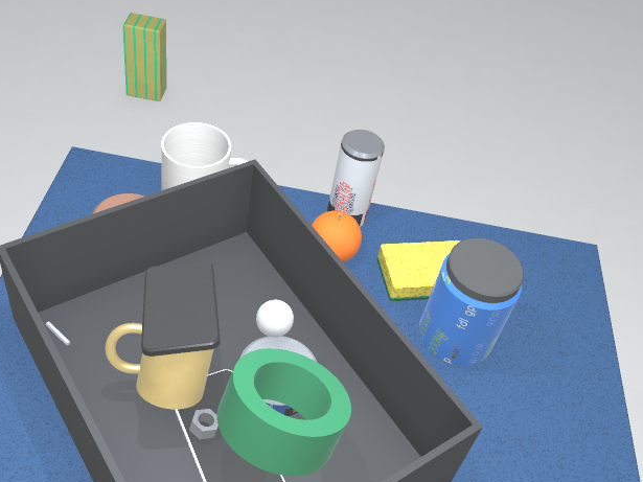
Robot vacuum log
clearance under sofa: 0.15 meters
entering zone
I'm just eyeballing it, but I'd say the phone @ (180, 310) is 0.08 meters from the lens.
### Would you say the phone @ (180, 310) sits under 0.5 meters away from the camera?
no

